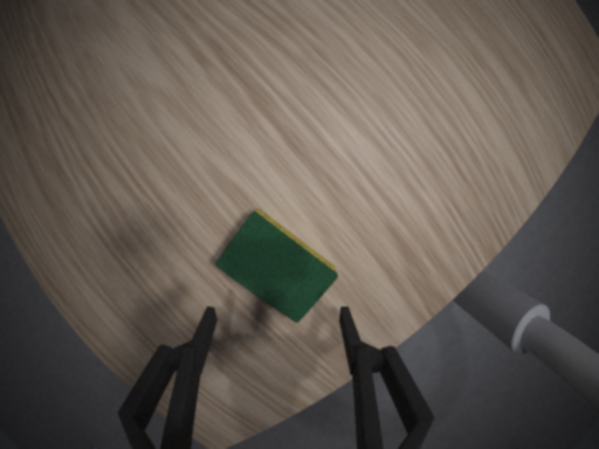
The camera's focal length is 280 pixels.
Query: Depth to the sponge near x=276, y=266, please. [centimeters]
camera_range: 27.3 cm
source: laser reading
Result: 27.3 cm
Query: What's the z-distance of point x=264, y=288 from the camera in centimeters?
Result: 27.7 cm
